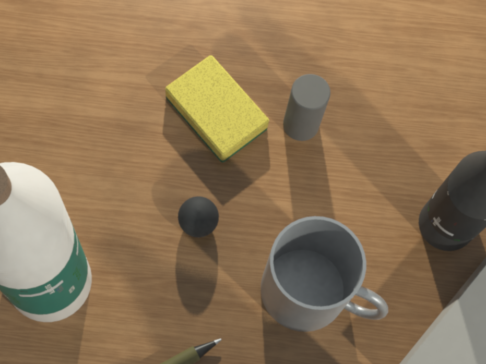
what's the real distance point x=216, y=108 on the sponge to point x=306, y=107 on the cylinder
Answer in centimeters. 11 cm
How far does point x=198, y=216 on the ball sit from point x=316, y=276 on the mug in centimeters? Looks like 13.9 cm.
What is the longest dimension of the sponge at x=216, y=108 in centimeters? Looks like 10.4 cm.
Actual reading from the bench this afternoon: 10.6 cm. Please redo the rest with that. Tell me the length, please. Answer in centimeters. According to the information above, 10.6 cm.
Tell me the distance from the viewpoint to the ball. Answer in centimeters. 94.1 cm from the camera.
